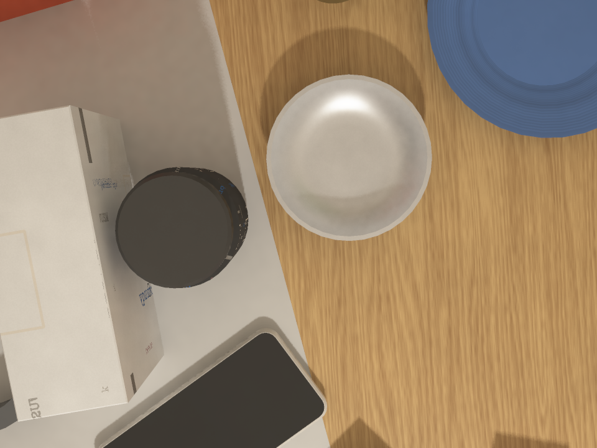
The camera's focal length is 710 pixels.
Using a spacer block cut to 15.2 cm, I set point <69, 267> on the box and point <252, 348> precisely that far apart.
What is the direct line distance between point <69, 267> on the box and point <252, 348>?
I get 15.2 cm.
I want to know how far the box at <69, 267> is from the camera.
The camera is 38.8 cm from the box at <69, 267>.
